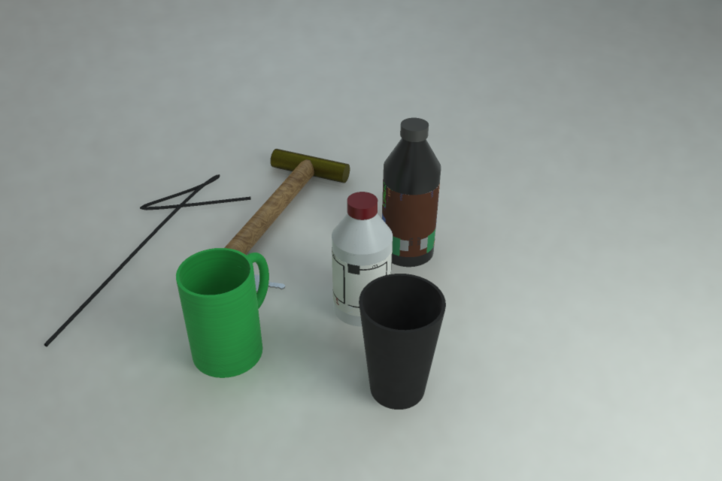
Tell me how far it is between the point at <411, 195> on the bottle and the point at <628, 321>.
~26.9 centimetres.
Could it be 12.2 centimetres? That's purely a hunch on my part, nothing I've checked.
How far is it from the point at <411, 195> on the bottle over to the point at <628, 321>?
~26.9 centimetres.
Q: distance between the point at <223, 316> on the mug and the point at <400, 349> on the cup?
~16.6 centimetres.
